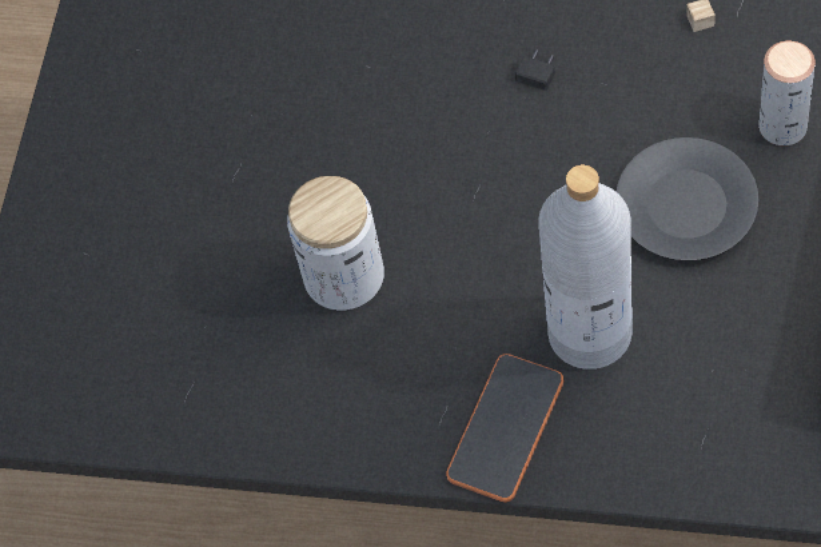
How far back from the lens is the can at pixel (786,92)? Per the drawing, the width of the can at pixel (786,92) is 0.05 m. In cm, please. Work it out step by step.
True size ≈ 5.0 cm (from the question)
Edge pixels: (763, 91), (811, 96)
Apparent size = √((811 − 763)² + (96 − 91)²) = 48 px
Focal length ≈ 2140 px
Distance from the camera = focal length × true size ÷ apparent size = 2140 × 5.0 ÷ 48 = 222.9 cm
